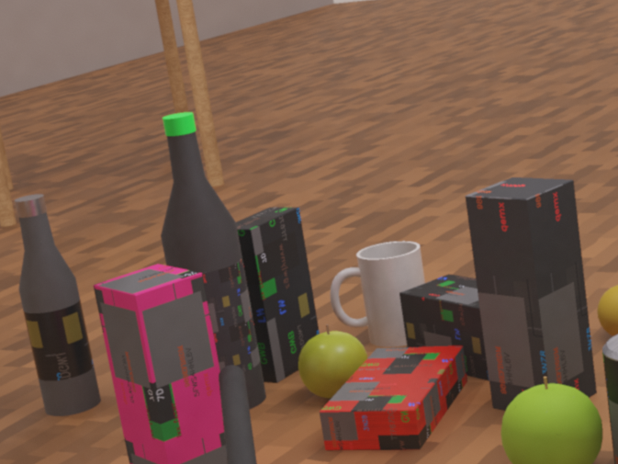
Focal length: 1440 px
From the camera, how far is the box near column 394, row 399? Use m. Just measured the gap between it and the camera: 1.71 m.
1.71 m
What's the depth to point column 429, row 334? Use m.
1.94 m
